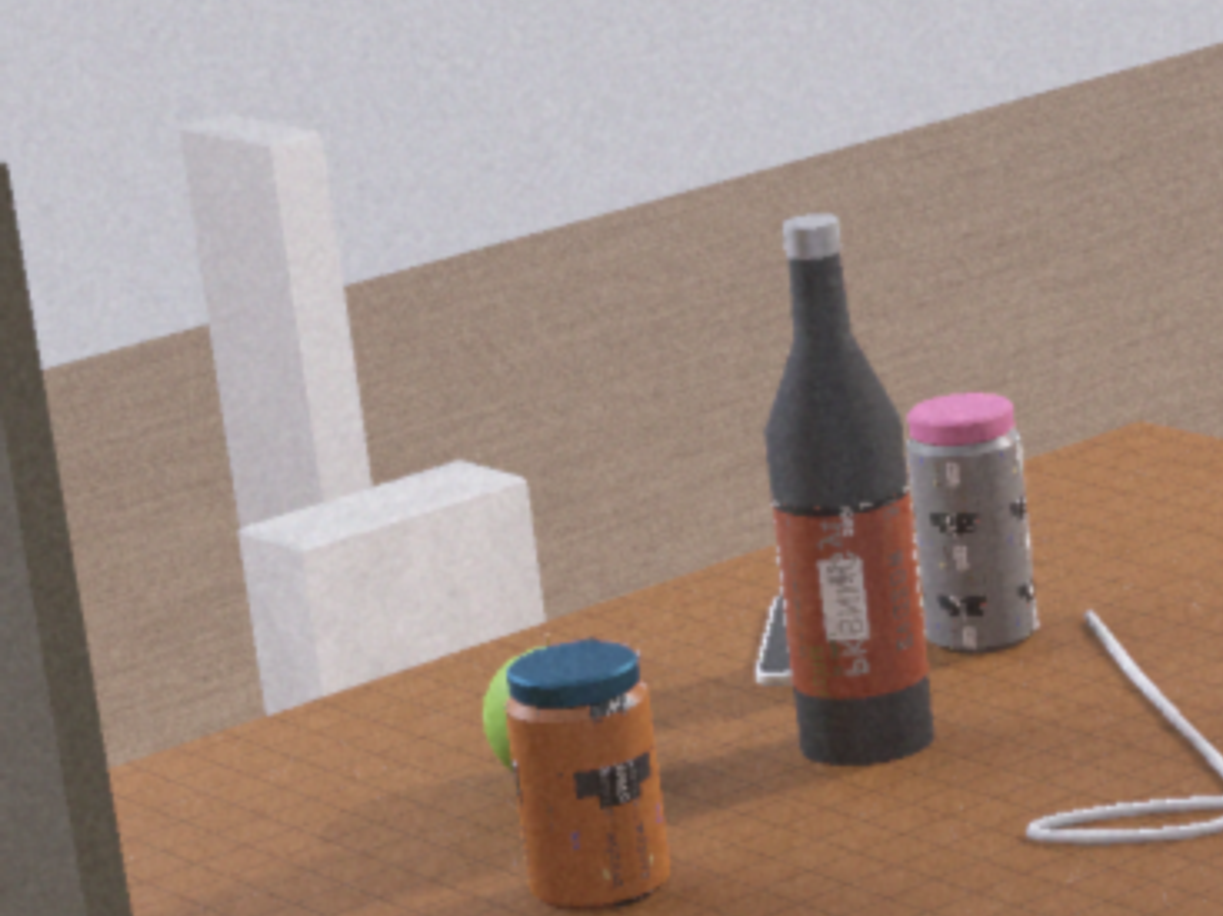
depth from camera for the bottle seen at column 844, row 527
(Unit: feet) Approx. 9 feet
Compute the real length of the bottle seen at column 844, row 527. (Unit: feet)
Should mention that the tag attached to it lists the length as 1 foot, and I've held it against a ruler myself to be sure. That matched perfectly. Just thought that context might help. 1 foot
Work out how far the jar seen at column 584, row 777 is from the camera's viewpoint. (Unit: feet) Approx. 8 feet
